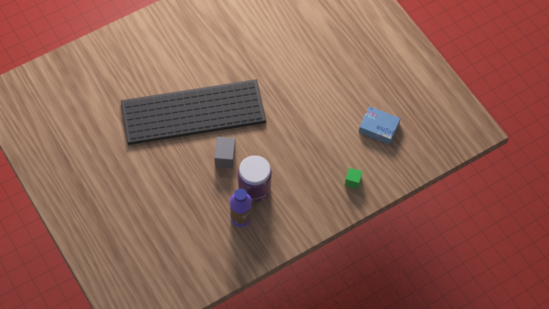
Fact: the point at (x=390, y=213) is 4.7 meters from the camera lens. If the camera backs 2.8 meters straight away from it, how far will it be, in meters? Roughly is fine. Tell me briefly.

That comes to 7.5 meters.

